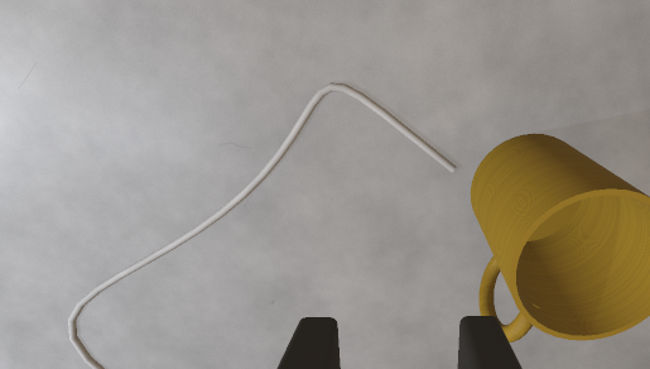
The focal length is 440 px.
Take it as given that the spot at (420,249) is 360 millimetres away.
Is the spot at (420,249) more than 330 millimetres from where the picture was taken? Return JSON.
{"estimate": true}

